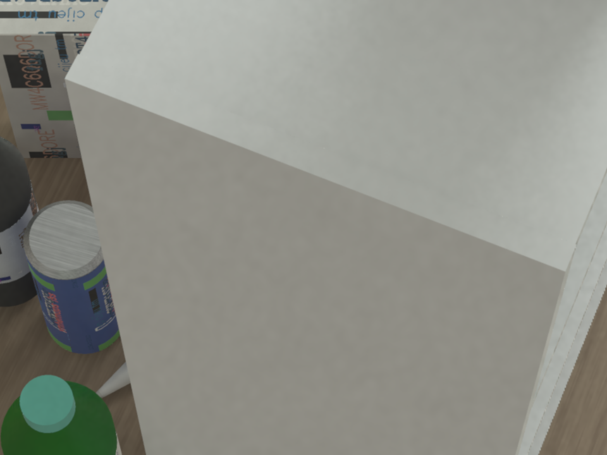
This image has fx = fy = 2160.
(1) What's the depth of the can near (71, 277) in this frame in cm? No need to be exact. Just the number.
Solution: 131
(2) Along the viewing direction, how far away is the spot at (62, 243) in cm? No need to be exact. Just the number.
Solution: 131
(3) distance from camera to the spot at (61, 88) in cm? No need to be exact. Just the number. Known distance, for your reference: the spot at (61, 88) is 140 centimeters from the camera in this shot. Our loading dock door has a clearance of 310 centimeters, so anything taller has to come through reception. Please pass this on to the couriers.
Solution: 140
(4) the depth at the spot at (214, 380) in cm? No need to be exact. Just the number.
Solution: 111
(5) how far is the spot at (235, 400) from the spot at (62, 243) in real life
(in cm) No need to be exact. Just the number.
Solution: 24
